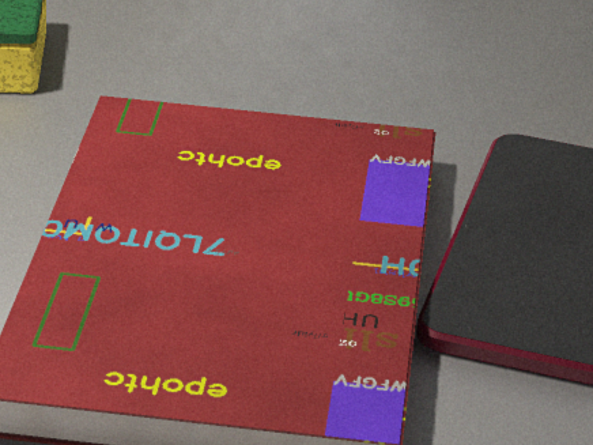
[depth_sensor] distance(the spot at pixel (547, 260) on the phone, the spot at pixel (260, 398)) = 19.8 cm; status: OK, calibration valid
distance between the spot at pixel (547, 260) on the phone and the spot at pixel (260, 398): 19.8 cm.
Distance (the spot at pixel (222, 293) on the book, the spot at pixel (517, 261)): 15.8 cm.
